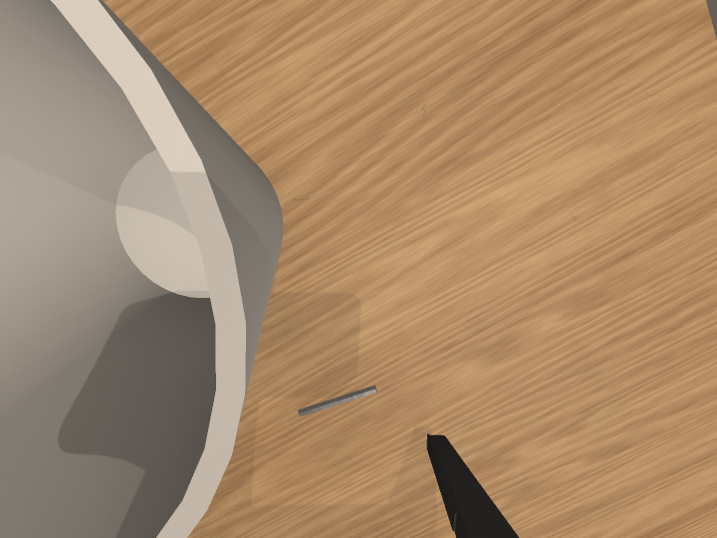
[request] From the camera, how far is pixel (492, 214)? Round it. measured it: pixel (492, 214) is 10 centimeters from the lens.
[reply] It's 10 centimeters, as stated.
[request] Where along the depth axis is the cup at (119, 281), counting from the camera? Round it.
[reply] The camera is 9 centimeters from the cup at (119, 281).
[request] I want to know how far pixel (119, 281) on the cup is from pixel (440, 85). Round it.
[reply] 10 centimeters
